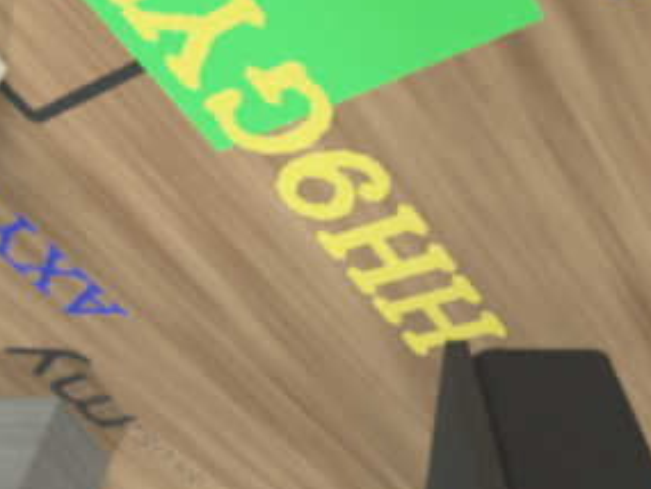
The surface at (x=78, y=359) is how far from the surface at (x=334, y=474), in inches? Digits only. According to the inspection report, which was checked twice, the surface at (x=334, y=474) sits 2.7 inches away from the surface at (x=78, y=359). 2.7
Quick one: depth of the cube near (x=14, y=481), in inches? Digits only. 9
